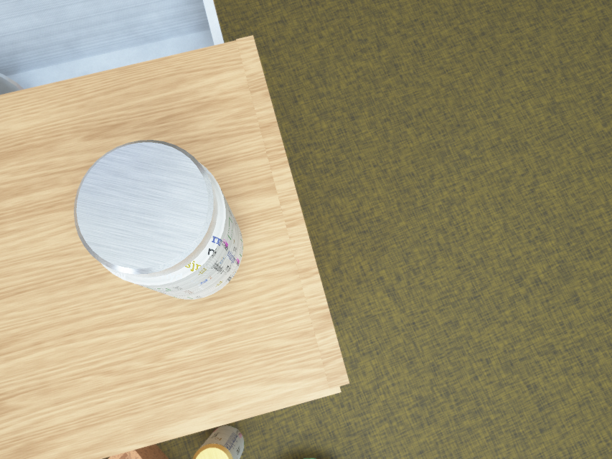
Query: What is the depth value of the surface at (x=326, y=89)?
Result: 84.2cm or so.
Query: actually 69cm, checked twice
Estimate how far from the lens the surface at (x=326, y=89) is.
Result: The depth is 69cm.
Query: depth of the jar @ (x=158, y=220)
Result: 16.1cm.
